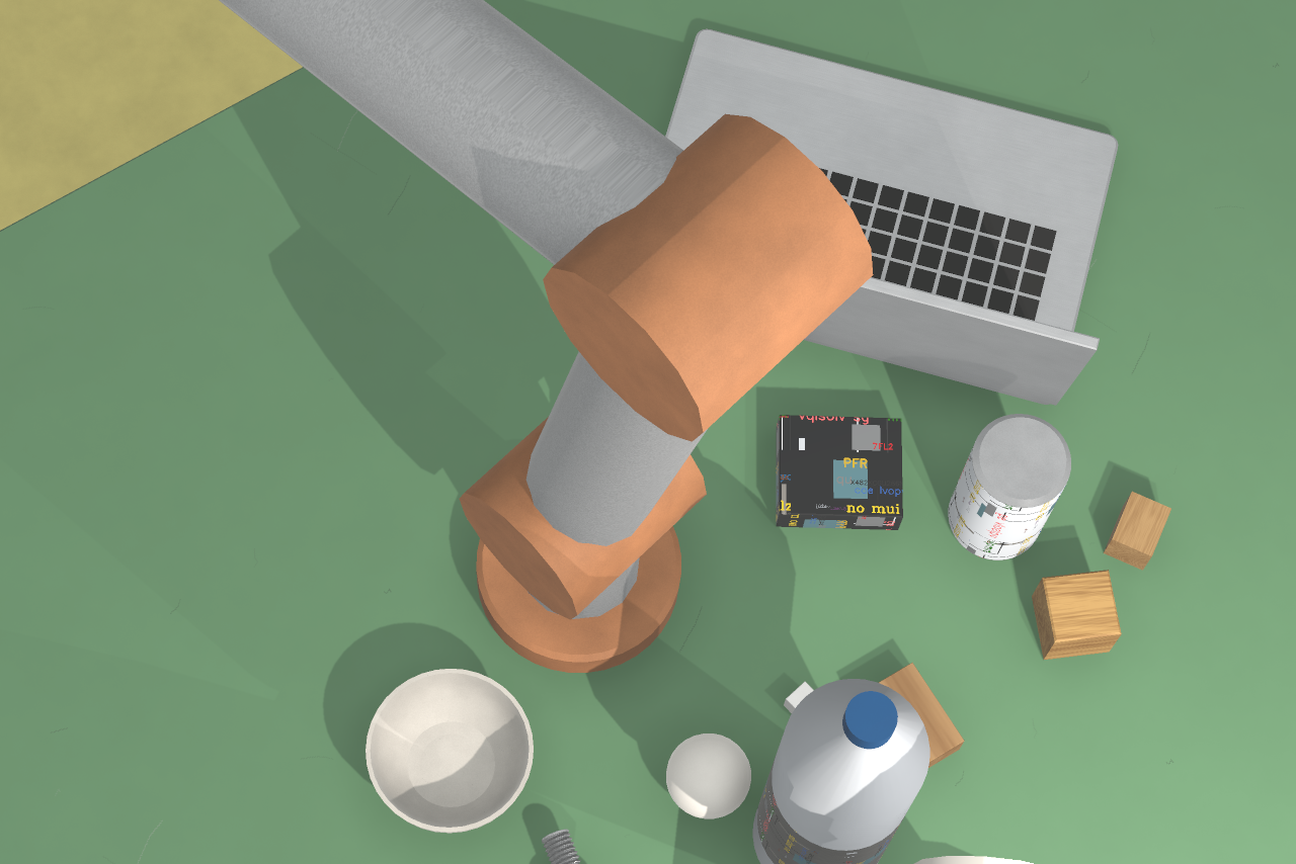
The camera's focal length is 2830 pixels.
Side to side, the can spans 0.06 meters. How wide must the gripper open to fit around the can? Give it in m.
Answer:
0.06 meters
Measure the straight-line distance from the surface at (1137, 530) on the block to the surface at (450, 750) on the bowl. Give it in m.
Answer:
0.46 meters
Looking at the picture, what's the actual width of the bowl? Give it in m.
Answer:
0.1 meters
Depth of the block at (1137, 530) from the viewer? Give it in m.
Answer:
1.82 meters
